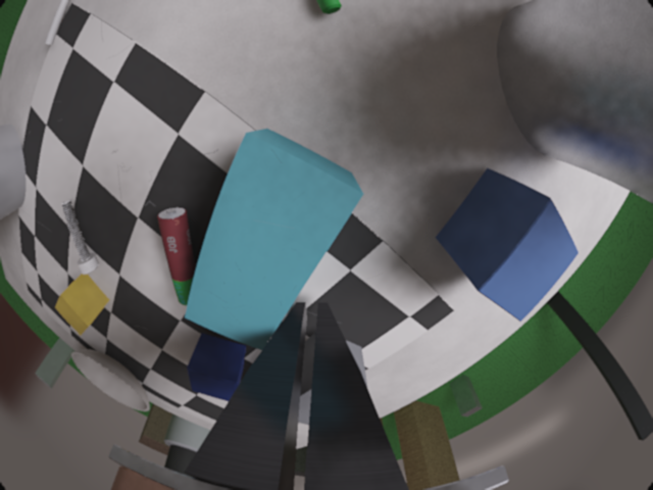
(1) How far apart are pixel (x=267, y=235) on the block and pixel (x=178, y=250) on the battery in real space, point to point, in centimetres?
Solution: 5.4 cm.
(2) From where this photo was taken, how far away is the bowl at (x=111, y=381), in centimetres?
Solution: 19.1 cm.
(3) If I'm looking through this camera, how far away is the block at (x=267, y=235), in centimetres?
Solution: 8 cm.
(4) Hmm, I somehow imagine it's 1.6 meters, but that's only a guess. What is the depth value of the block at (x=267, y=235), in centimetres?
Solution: 8 cm.
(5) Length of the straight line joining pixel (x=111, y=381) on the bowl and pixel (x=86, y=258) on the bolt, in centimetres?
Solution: 20.6 cm.
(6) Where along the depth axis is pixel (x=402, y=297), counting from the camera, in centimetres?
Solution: 13.4 cm.
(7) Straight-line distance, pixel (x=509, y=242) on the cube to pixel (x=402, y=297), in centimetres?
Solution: 7.1 cm.
